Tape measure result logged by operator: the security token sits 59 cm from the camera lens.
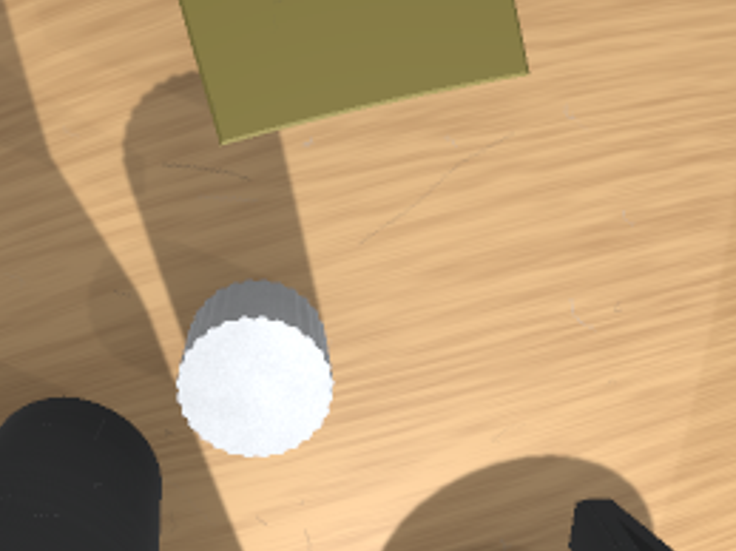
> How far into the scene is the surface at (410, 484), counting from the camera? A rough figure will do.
22 cm
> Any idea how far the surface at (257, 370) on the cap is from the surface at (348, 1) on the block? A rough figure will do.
9 cm
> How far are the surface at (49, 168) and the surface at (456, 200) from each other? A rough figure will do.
10 cm
